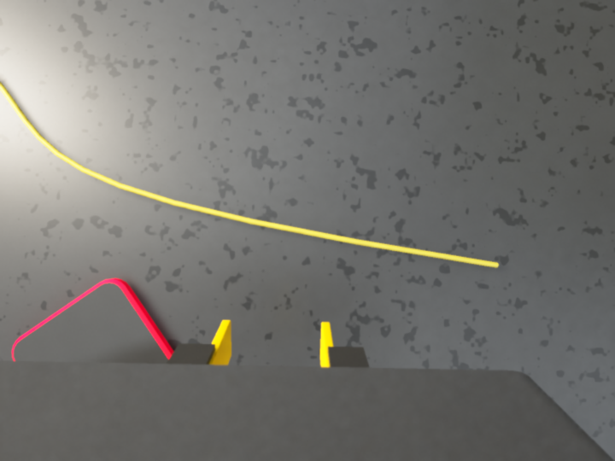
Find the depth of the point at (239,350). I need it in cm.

21.2cm

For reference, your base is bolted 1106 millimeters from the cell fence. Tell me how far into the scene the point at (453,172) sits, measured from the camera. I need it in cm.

22.2cm

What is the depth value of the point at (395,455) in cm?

6.6cm

